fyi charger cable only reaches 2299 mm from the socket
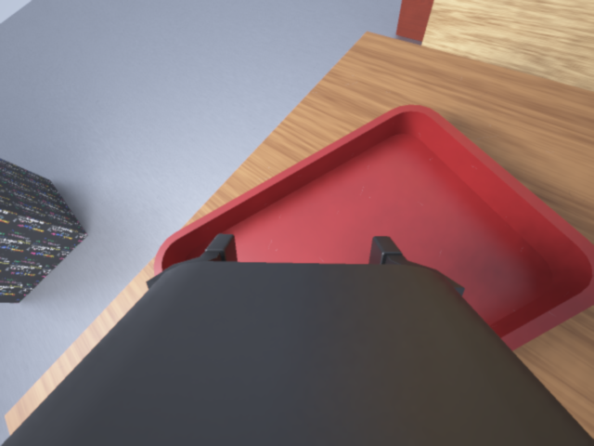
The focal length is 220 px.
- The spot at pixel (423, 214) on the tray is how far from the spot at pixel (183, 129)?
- 1361 mm.
